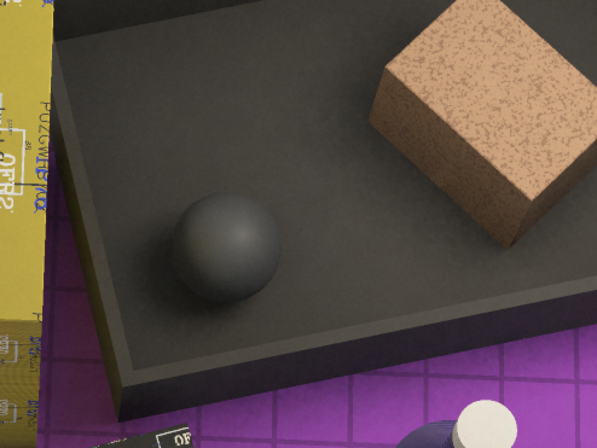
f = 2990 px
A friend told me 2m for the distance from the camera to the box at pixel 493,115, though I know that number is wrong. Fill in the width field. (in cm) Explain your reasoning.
Depth ≈ 179.8 cm
Edge pixels: (414, 40), (572, 187)
Size in pixels = sqrt((572 - 414)^2 + (187 - 40)^2) = 216 px
Actual size = depth * size in pixels / focal length = 179.8 * 216 / 2990 = 13.0 cm
